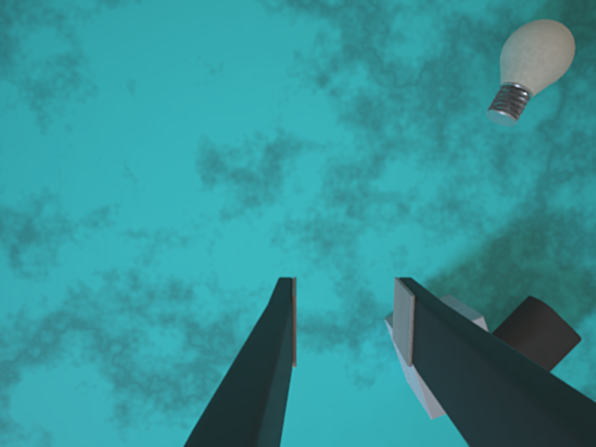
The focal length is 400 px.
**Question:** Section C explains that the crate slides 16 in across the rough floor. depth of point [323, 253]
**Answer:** It's about 9.2 in away.

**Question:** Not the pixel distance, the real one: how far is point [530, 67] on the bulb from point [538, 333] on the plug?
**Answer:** Looks like 5.6 in.

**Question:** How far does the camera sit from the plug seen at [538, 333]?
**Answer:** Around 8.8 in.

